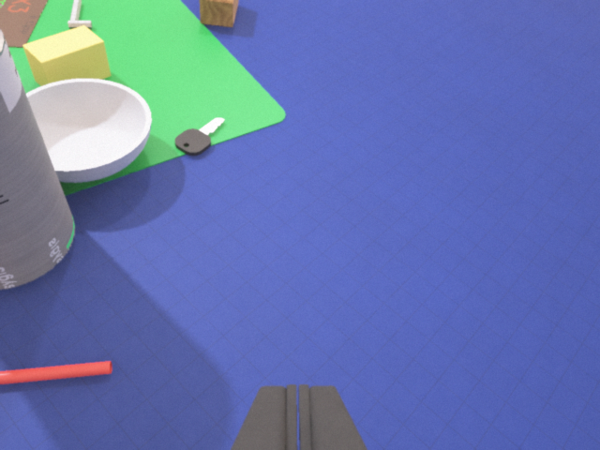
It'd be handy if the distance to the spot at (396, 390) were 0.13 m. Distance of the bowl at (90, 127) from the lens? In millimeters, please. 330 millimeters
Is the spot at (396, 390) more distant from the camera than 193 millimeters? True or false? True
